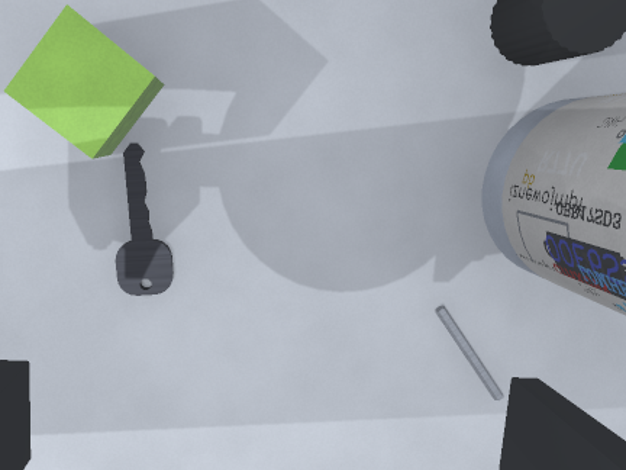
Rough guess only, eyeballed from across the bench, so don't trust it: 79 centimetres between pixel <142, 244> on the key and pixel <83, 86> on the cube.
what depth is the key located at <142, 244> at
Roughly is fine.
The camera sees the key located at <142, 244> at a depth of 19 centimetres.
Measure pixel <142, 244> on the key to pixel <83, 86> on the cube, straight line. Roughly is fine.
The straight-line distance between pixel <142, 244> on the key and pixel <83, 86> on the cube is 6 centimetres.
